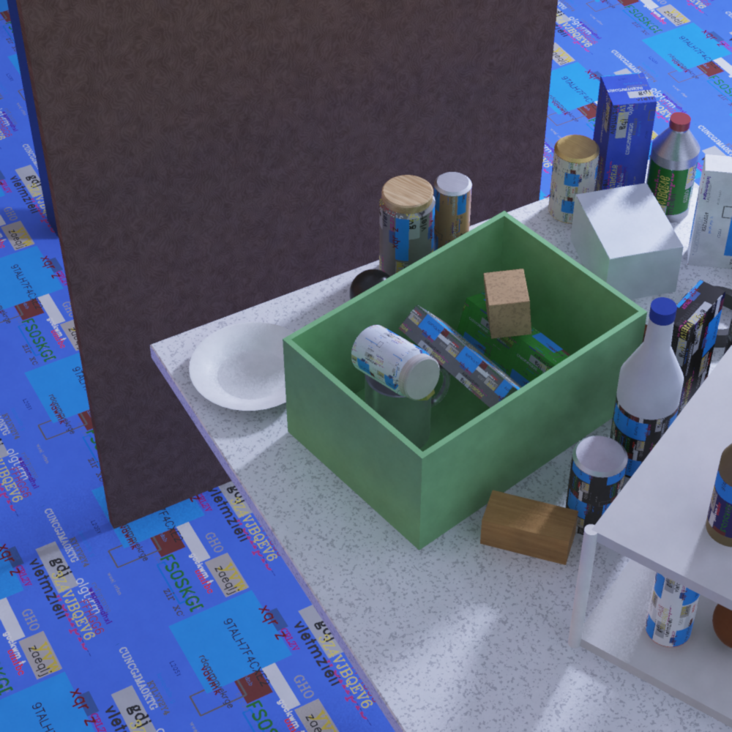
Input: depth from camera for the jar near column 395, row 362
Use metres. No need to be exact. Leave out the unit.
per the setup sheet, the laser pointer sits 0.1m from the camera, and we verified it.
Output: 2
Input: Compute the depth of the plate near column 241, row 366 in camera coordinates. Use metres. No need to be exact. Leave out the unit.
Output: 2.2
